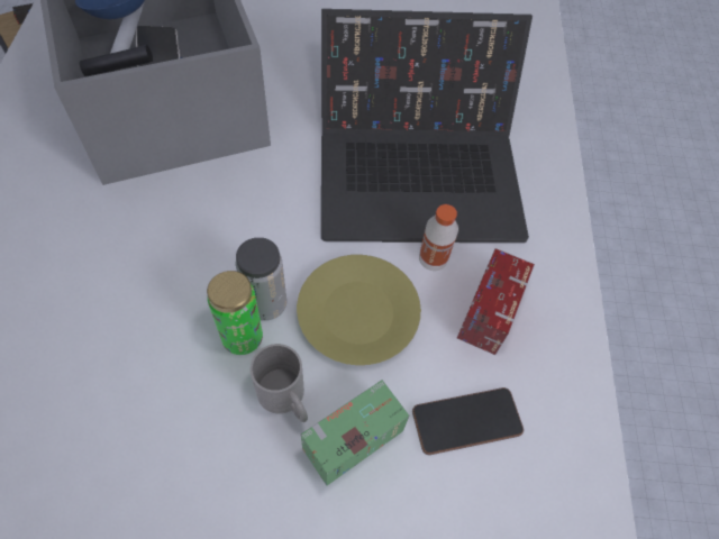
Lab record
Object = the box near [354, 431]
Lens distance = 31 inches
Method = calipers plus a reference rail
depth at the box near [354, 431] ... 31 inches.
